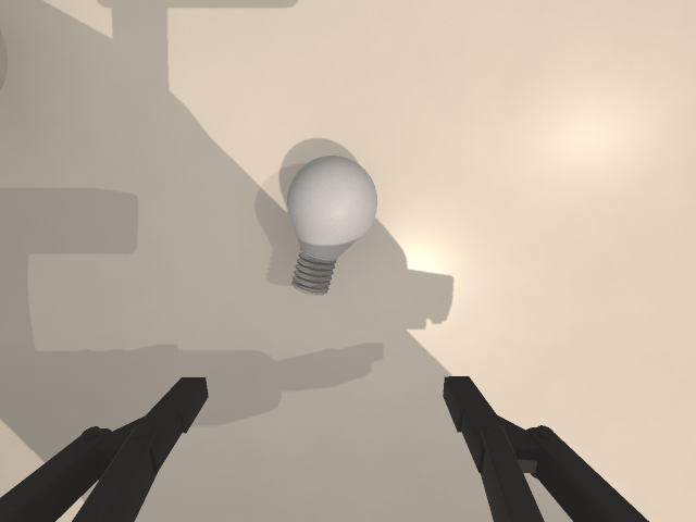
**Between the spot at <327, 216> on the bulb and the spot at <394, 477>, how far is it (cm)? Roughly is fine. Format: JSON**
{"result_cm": 16}

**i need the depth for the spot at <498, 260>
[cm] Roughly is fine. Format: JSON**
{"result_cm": 16}

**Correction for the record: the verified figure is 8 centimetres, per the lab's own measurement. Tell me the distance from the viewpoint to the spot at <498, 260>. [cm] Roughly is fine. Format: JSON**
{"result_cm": 8}

